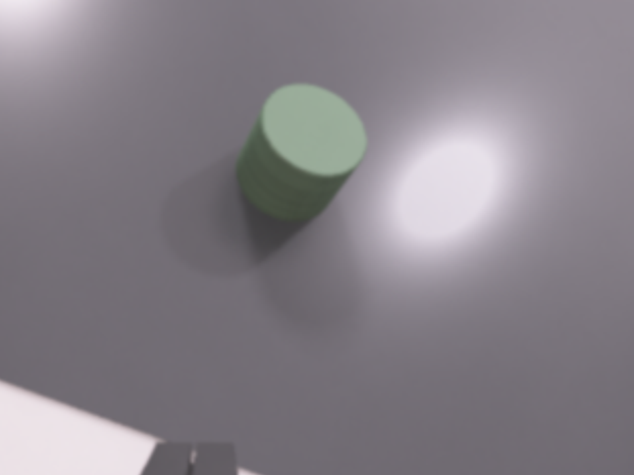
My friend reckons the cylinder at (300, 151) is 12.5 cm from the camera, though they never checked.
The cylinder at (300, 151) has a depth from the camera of 21.1 cm.
